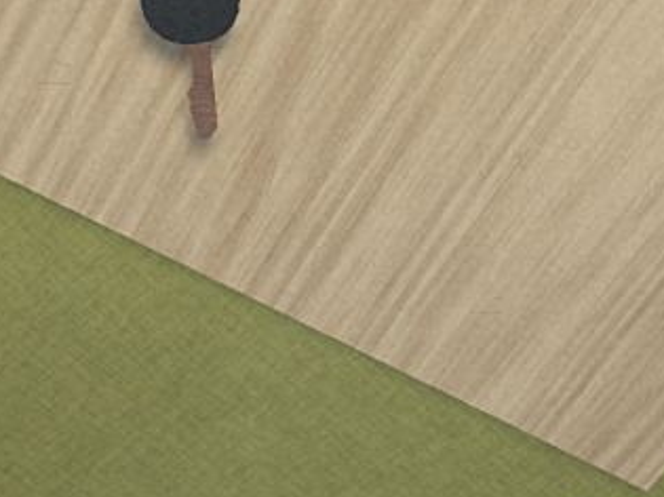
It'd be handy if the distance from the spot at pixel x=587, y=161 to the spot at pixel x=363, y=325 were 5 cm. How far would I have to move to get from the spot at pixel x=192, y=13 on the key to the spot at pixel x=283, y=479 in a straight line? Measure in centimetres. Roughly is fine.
16 cm.
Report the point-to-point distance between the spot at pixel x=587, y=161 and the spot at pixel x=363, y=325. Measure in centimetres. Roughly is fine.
9 cm.
